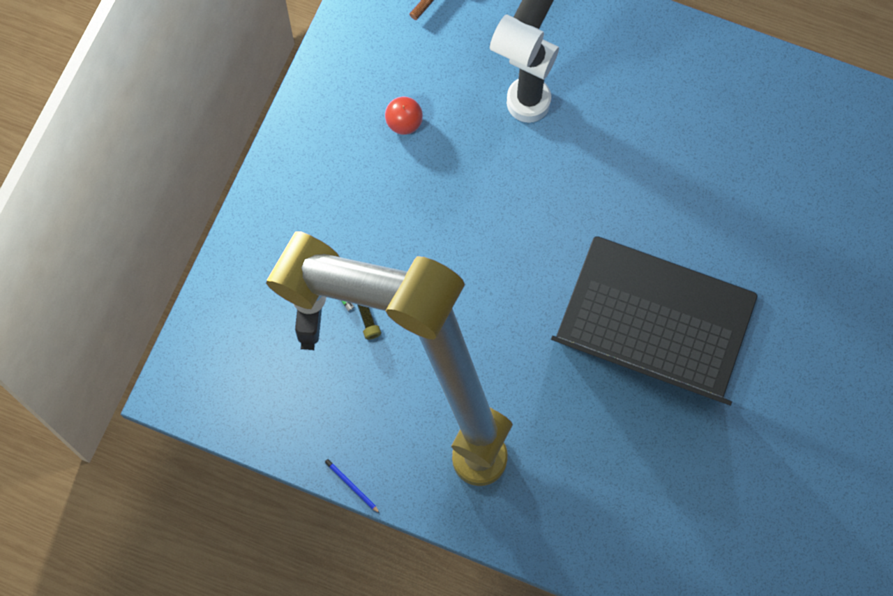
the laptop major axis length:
0.3 meters
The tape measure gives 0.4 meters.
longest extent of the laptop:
0.4 meters
